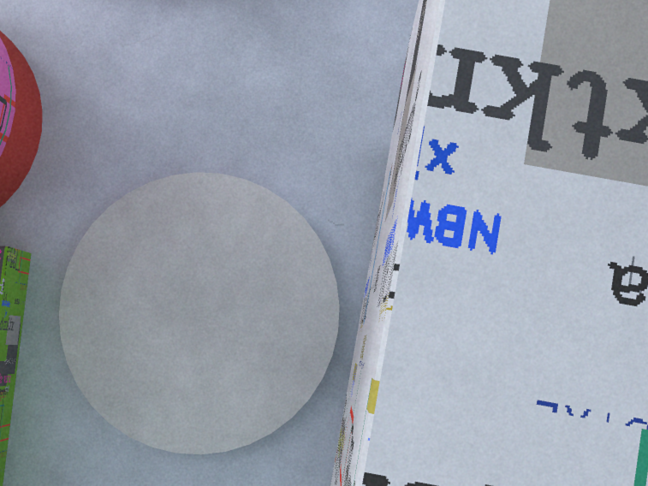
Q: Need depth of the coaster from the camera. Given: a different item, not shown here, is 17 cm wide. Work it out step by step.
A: Real span ≈ 10.2 cm
Endpoints: (72, 376), (324, 250)
Span in the image = sqrt((324 - 72)^2 + (376 - 250)^2) = 282 px
Focal length ≈ 1240 px
Depth = focal length * real span / span in the image = 1240 * 10.2 / 282 = 44.9 cm
